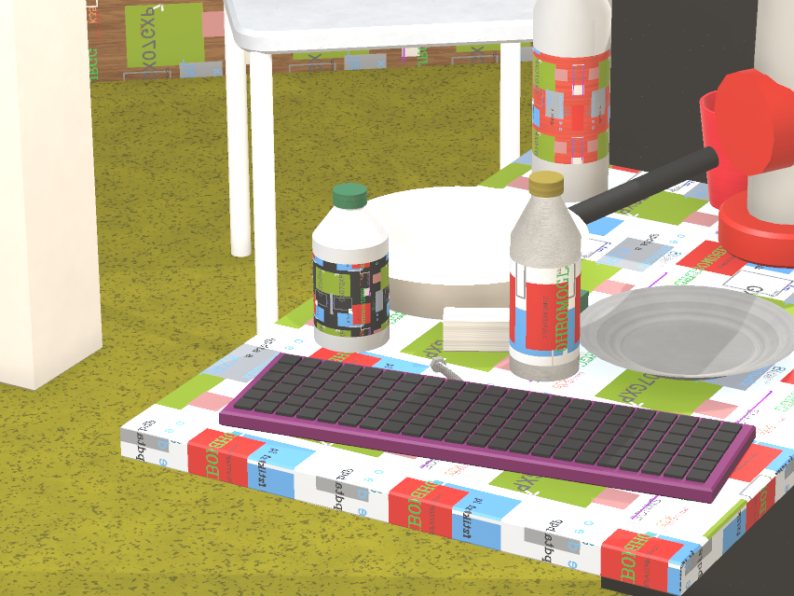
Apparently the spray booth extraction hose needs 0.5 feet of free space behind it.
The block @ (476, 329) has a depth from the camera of 10 feet.
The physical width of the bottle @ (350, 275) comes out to 0.2 feet.
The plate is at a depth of 10.2 feet.
